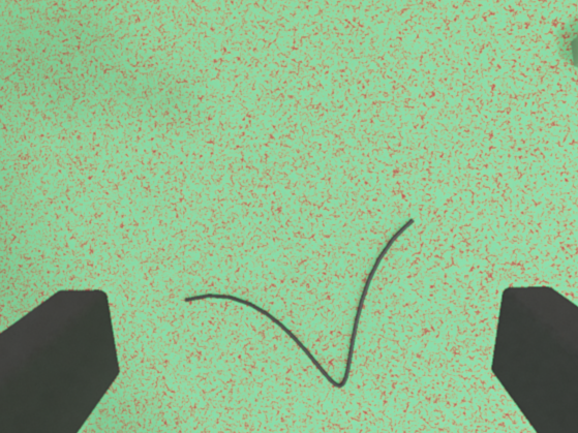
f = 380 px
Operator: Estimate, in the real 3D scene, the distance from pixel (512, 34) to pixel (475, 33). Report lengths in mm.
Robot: 33 millimetres
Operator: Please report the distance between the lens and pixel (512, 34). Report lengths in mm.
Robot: 341 millimetres
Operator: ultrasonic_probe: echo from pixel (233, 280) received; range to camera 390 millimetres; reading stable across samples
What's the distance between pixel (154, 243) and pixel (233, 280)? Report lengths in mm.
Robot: 95 millimetres
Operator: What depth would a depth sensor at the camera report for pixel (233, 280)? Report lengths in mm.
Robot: 390 millimetres
